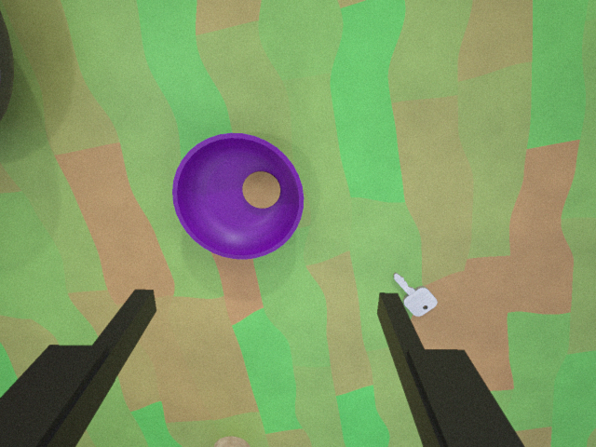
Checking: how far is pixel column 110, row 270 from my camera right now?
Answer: 27.2 cm
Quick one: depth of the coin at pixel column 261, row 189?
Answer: 24 cm
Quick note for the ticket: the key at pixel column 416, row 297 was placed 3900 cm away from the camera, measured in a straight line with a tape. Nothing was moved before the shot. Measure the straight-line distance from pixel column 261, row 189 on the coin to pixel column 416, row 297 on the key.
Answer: 14.4 cm
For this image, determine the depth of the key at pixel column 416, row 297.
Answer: I think there's been a mix-up: it looks like 27.2 cm, not 3900 cm.
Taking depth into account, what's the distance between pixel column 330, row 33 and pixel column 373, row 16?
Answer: 2.7 cm
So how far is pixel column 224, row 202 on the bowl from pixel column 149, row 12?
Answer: 12.2 cm
